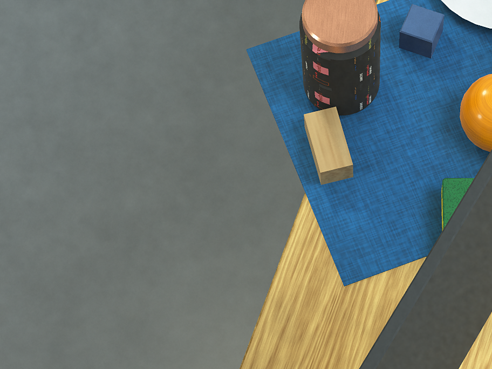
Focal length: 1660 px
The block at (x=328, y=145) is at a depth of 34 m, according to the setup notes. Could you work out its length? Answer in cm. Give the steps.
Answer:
34 m can't be right, so I'll go by the picture.
Distance from the camera ≈ 147.3 cm
Opposite edges: (318, 110), (338, 180)
Span in the image = √((338 - 318)² + (180 - 110)²) = 73 px
Actual span = distance from the camera · span in the image / focal length = 147.3 · 73 / 1660 = 6.5 cm
